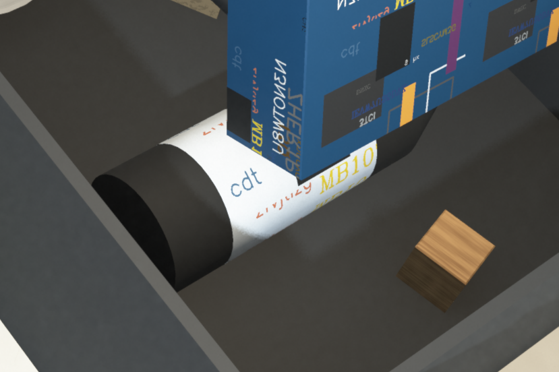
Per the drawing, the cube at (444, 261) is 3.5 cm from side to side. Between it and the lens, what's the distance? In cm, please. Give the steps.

Physical size = 3.5 cm (your figure)
Edges: (419, 241), (469, 279)
Size in the image = √((469 − 419)² + (279 − 241)²) = 63 px
Focal length ≈ 1400 px
Distance = focal length × physical size ÷ size in the image = 1400 × 3.5 ÷ 63 = 77.8 cm
